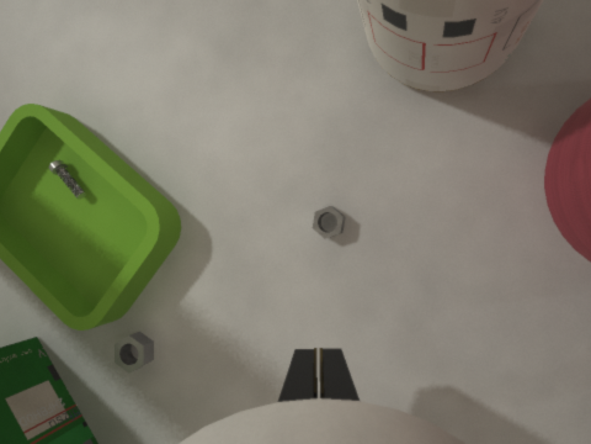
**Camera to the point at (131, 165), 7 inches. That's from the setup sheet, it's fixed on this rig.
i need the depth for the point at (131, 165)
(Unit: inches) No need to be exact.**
7 inches

